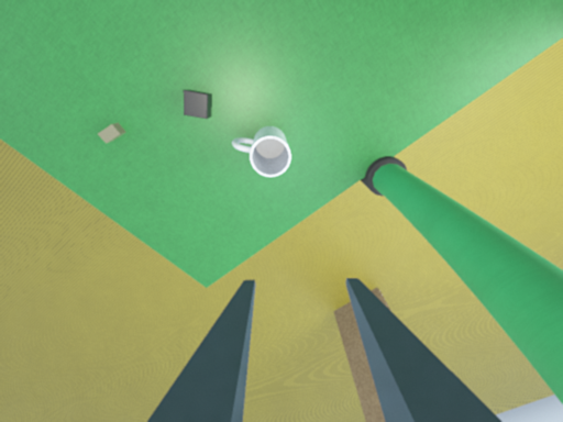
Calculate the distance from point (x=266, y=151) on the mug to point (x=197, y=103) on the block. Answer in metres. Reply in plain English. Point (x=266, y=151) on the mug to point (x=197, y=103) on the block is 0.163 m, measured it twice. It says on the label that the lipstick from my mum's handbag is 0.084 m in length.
Straight-line distance, point (x=266, y=151) on the mug to point (x=197, y=103) on the block: 0.163 m.
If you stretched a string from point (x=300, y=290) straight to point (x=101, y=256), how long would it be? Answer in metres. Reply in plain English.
Point (x=300, y=290) and point (x=101, y=256) are 1.38 m apart.
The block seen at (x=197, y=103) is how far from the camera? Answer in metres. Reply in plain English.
Along the camera's viewing axis, the block seen at (x=197, y=103) is 0.431 m out.
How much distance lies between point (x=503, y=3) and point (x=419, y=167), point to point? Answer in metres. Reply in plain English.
Going straight from point (x=503, y=3) to point (x=419, y=167) covers 1.027 m.
